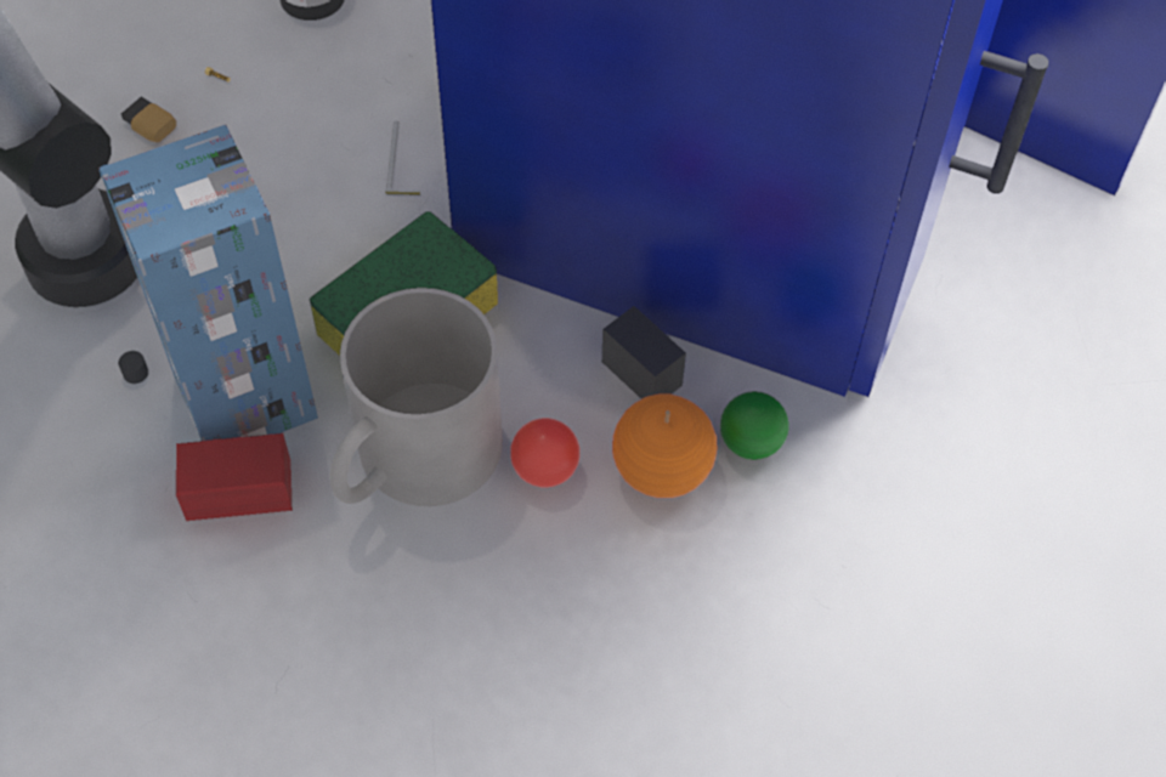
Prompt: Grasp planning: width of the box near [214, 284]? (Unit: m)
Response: About 0.075 m.

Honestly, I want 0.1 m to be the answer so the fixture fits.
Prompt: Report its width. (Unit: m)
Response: I'd say 0.075 m.

